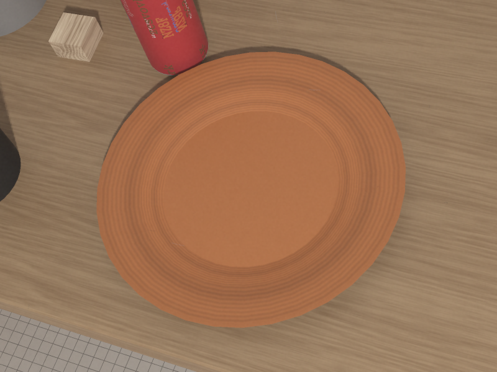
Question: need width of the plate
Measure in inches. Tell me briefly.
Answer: I'd put it at 9.2 inches.

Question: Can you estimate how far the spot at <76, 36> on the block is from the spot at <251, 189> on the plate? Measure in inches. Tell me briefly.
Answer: That's roughly 8.5 inches.

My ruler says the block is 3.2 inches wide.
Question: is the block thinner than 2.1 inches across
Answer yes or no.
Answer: No

